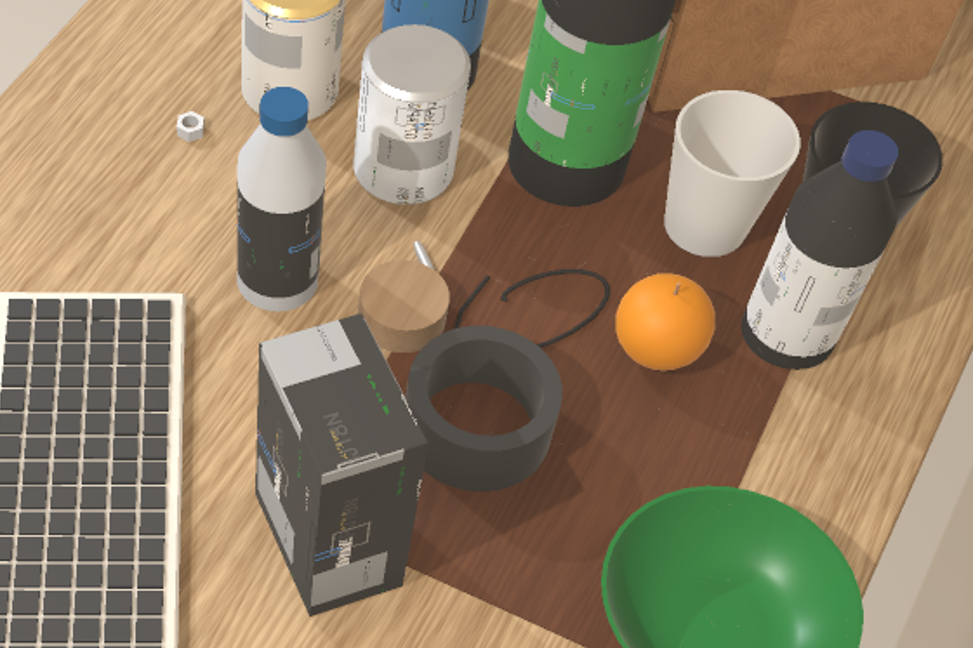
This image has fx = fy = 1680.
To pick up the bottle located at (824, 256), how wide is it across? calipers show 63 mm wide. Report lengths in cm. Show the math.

Actual span = 6.3 cm (given)
No estimate is needed, so the answer is 6.3 cm.
